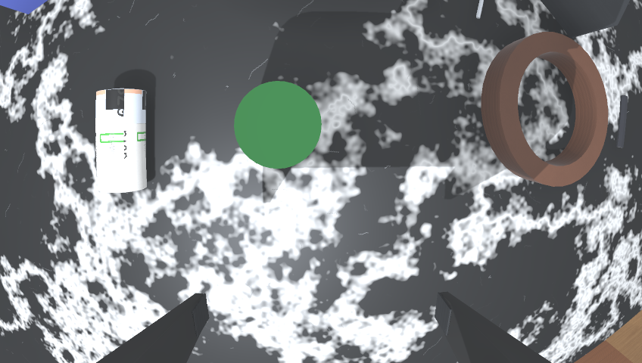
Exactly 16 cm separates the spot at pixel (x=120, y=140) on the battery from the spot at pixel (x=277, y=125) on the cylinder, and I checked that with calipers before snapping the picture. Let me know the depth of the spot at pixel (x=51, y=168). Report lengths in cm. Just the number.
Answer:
27.4
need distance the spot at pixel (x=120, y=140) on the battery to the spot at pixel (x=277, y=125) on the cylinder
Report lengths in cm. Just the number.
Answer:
16
